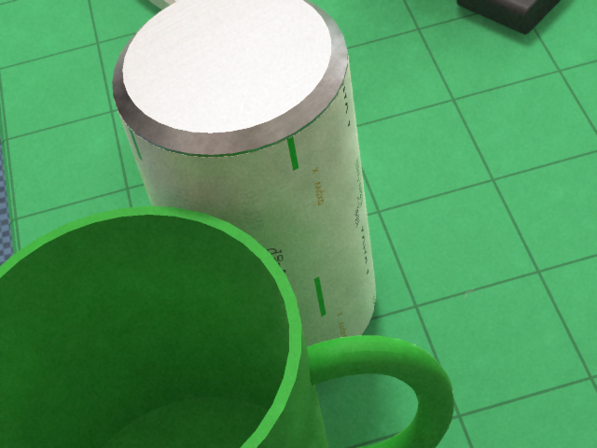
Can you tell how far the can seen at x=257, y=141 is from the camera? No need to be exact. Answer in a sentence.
The depth is 29 centimeters.
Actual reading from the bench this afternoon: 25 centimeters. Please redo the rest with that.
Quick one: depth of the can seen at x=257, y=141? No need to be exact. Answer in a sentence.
You said it's 25 centimeters.
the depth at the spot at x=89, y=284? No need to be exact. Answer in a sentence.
The camera is 28 centimeters from the spot at x=89, y=284.
